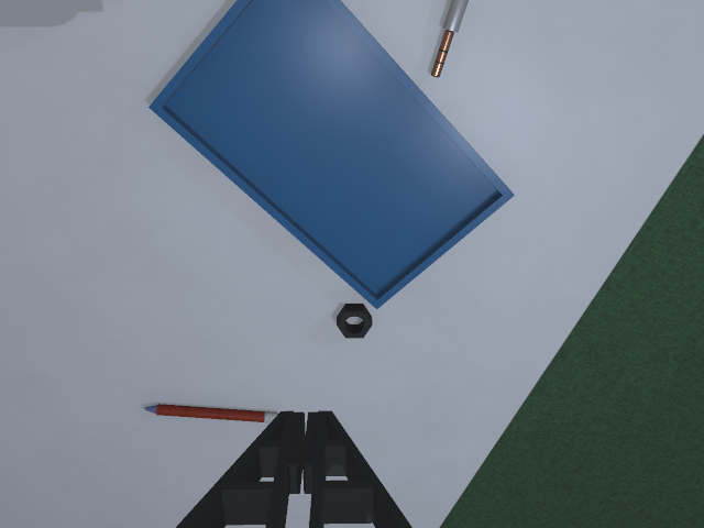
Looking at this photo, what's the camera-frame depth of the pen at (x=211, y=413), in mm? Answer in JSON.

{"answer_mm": 494}

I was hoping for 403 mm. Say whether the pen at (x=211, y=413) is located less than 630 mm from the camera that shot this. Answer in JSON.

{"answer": true}

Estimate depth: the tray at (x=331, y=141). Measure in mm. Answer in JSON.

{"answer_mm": 389}

